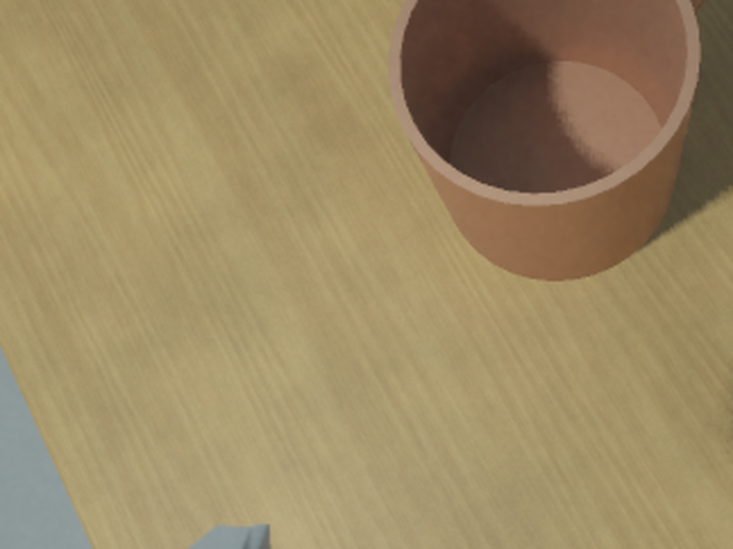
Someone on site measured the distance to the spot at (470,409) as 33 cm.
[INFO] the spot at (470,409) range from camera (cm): 33
